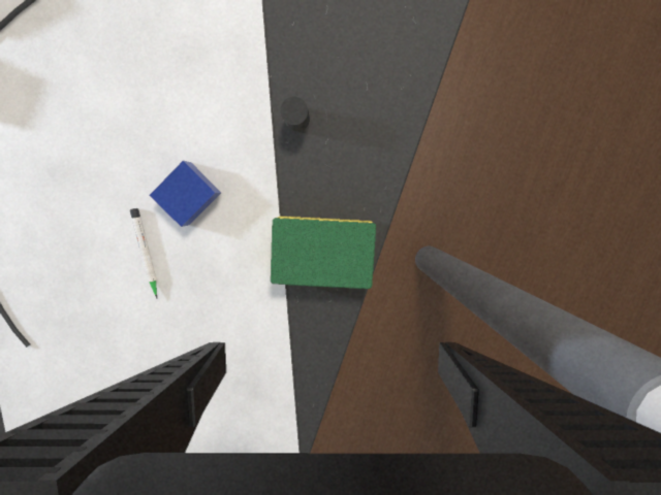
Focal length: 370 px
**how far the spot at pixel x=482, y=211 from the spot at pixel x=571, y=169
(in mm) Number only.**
315

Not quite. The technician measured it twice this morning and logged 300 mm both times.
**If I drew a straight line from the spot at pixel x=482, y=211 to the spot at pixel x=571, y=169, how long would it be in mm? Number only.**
300

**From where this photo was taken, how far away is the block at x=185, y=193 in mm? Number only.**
308

